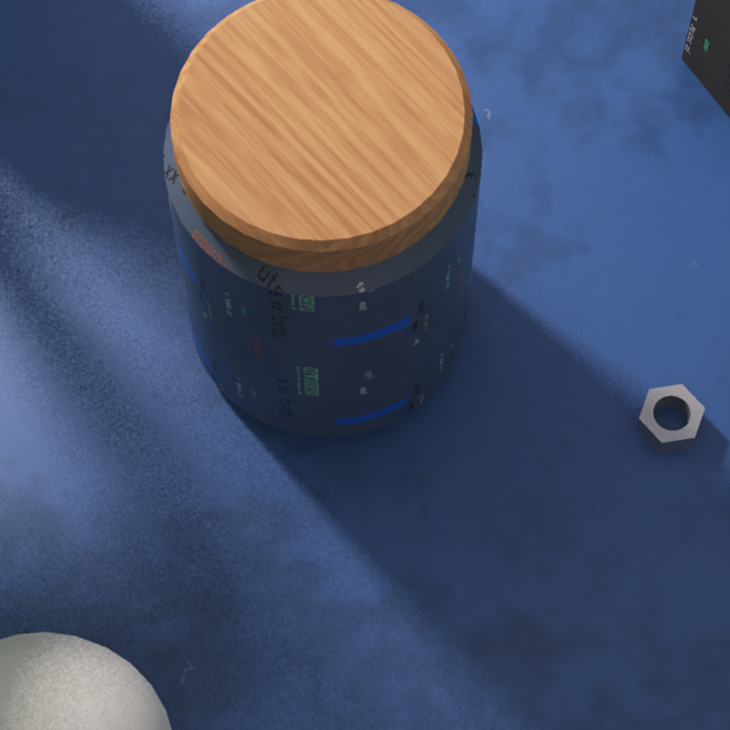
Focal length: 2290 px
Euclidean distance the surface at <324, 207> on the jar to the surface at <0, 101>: 18 cm.
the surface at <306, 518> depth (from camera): 62 cm.
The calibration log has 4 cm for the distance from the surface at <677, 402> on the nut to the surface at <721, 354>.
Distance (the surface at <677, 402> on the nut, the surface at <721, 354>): 4 cm.
